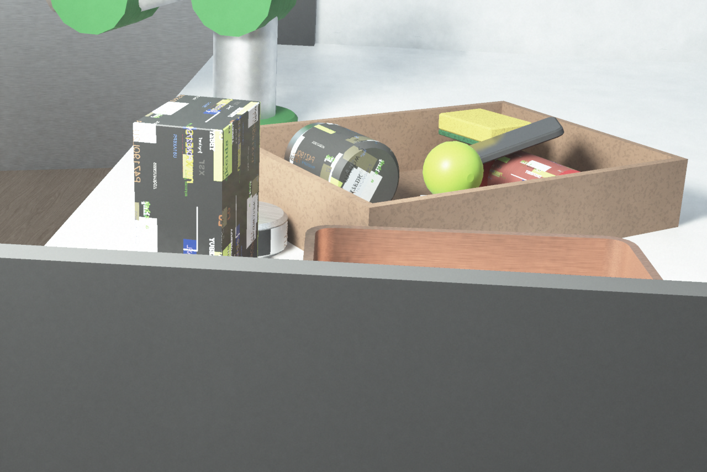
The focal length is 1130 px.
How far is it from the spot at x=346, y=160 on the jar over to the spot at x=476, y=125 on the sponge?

21 cm

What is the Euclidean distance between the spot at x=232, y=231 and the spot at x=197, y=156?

7 cm

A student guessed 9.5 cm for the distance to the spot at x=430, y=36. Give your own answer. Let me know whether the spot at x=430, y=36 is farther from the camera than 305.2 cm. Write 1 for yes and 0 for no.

0

